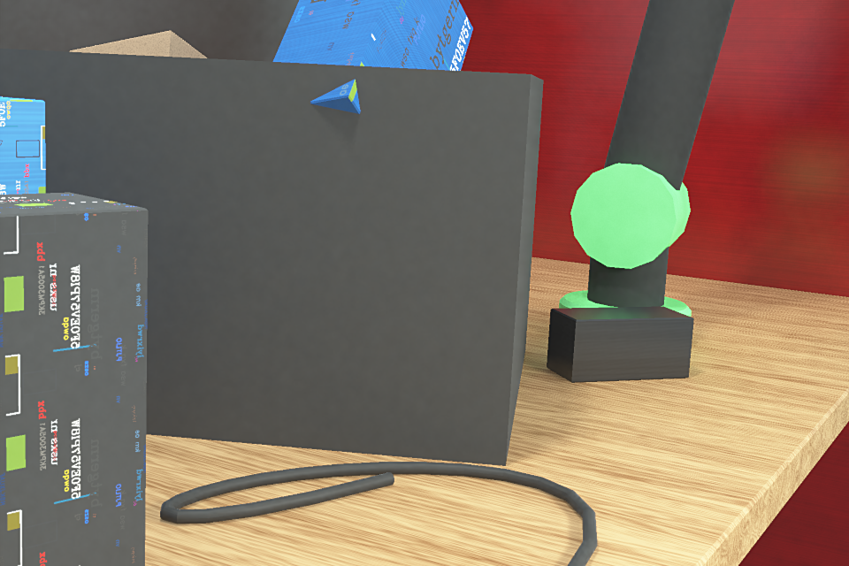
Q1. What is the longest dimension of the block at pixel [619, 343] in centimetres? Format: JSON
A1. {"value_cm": 10.8}

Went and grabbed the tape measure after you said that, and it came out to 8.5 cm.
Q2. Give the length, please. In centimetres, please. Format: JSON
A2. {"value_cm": 8.5}

